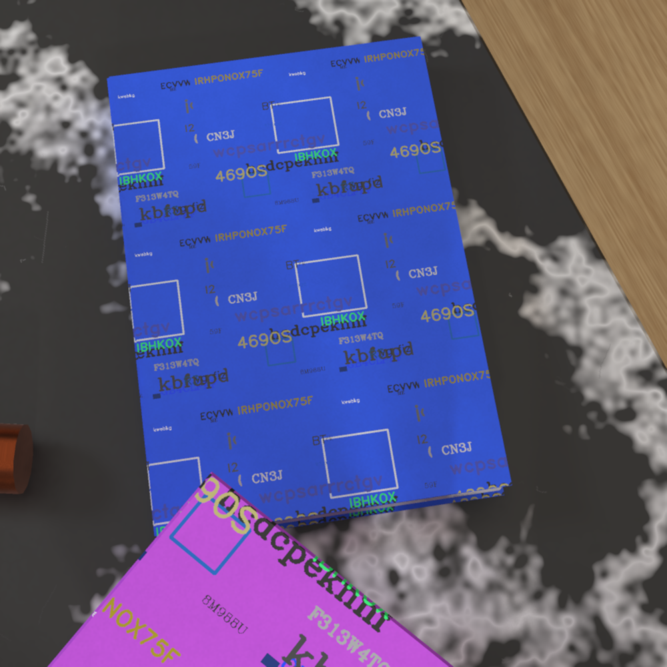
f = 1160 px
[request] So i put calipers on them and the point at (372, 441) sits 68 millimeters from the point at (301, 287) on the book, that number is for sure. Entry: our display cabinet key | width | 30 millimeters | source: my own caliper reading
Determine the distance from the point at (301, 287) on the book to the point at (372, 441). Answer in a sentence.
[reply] I get 68 millimeters.
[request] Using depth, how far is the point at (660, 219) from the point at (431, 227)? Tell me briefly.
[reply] 796 millimeters
